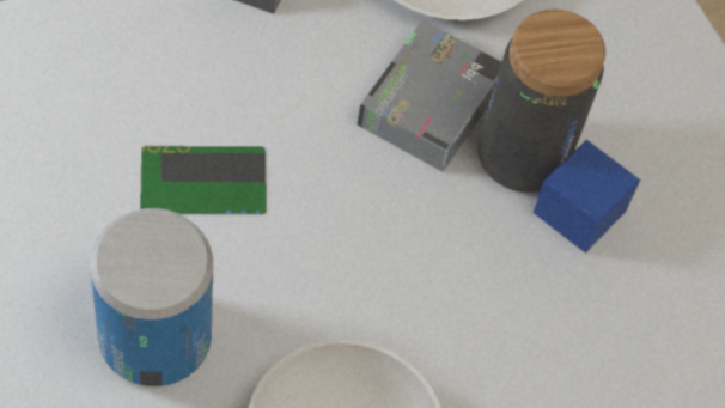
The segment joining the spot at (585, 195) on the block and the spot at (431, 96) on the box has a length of 5 in.
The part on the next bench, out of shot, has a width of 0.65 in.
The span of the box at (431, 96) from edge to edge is 3 in.
